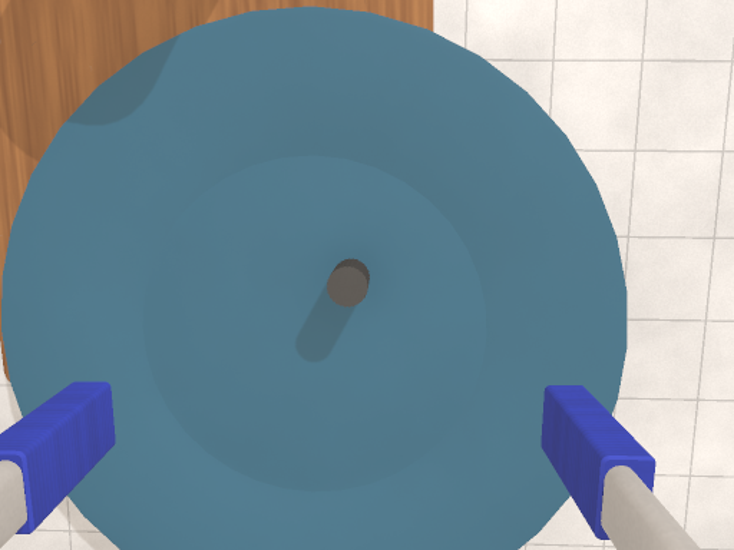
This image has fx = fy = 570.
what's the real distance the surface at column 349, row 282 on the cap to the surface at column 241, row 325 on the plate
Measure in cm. That's roughly 6.2cm.
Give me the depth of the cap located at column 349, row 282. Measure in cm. Close to 22.4cm.
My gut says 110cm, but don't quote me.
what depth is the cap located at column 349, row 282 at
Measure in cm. It's 22.4cm away.
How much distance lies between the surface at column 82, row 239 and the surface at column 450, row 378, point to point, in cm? Somewhere around 17.3cm.
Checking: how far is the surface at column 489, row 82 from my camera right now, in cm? It's about 22.5cm away.
